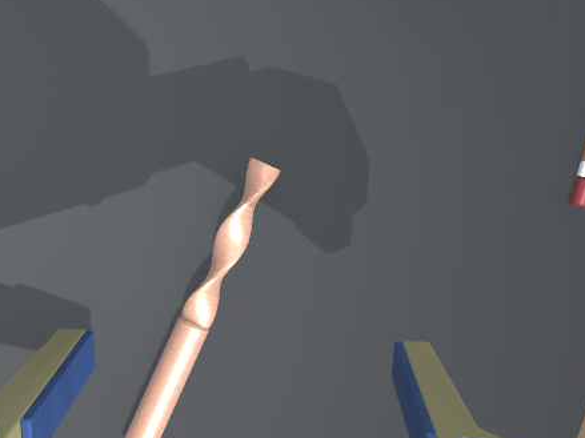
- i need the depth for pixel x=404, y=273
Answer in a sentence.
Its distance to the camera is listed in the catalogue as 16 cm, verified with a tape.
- The camera is 16 cm from pixel x=404, y=273.
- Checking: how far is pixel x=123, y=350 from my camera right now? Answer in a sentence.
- The depth is 12 cm.
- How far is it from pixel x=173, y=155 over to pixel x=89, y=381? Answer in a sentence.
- I get 4.8 cm.
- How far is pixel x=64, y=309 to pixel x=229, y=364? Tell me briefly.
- Straight line: 4.1 cm.
